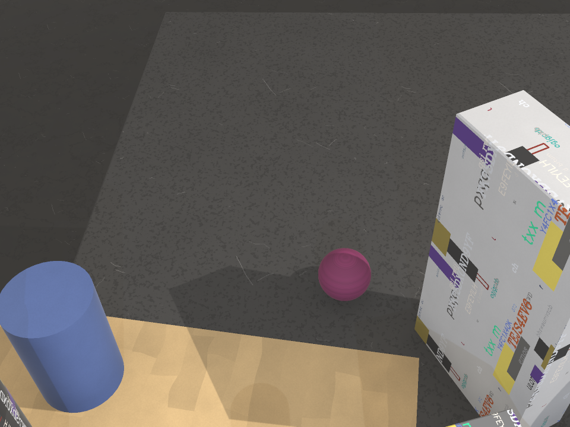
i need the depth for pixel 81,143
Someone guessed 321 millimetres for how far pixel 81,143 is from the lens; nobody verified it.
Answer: Approx. 1859 millimetres
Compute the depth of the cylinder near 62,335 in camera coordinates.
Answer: Approx. 358 millimetres
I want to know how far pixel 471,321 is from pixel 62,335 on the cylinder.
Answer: Approx. 225 millimetres
